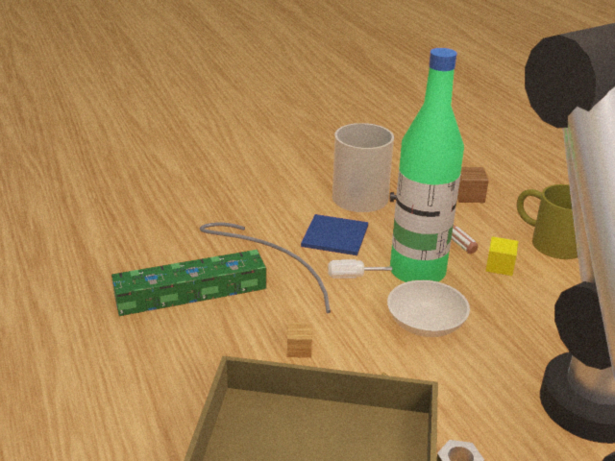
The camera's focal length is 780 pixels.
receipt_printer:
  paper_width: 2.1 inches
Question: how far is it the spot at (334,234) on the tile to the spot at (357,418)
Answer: 13.7 inches.

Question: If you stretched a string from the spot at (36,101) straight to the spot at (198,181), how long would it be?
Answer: 18 inches.

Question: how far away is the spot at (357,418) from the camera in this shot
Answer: 32.1 inches.

